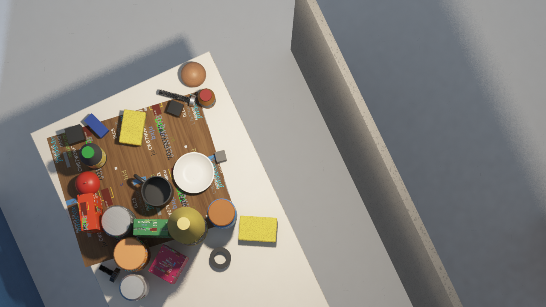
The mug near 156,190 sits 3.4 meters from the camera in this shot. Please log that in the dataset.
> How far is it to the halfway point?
1.7 meters
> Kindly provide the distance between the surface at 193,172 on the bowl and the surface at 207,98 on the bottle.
0.21 meters
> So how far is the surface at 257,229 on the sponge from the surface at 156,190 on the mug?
0.28 meters
